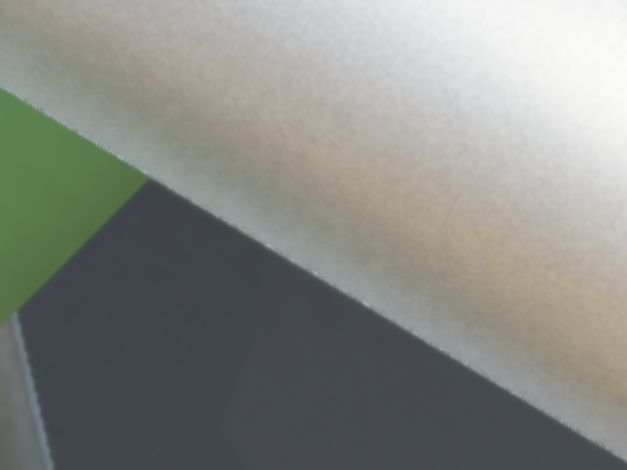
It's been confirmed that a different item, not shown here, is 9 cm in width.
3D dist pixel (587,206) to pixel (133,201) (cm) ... 43
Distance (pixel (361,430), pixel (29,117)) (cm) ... 24
